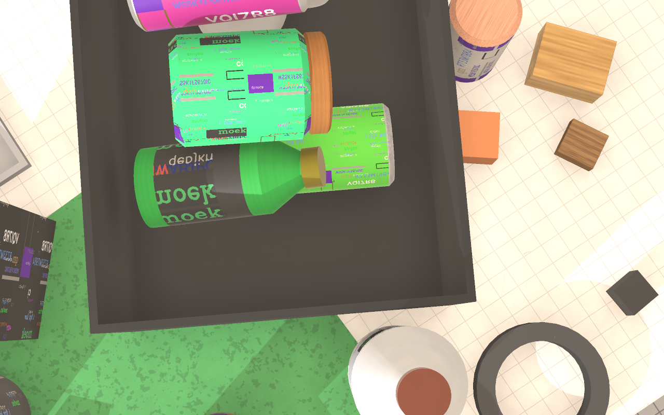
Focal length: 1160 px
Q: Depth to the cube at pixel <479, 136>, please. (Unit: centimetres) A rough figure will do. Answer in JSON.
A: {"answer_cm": 93}
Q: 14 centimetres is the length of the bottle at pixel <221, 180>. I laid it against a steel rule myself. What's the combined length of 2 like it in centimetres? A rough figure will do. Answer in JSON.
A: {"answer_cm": 28}
